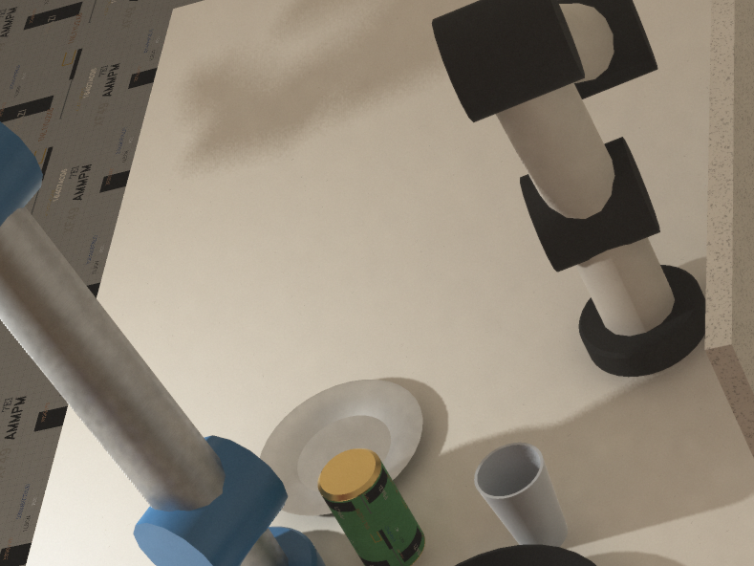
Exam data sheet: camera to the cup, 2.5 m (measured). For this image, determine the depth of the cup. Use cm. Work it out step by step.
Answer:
Depth: about 250.0 cm (given)
Answer: 250.0 cm
